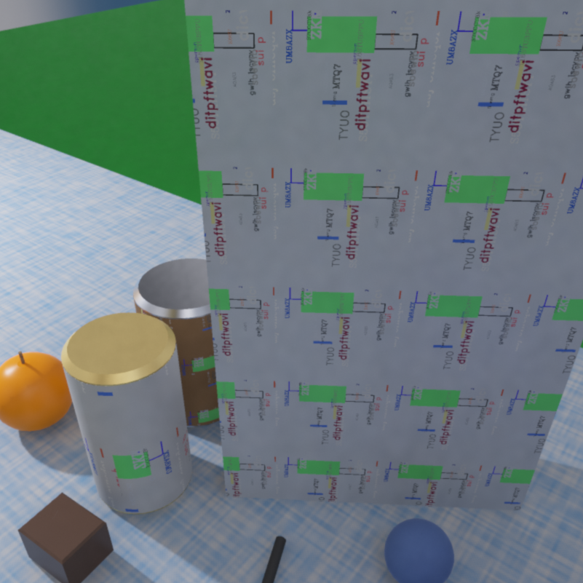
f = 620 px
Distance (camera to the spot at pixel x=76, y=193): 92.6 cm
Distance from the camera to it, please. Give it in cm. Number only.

92.6

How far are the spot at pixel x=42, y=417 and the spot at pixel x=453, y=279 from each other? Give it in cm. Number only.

34.9

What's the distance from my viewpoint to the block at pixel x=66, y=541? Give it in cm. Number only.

39.9

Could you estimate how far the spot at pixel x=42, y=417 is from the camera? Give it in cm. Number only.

50

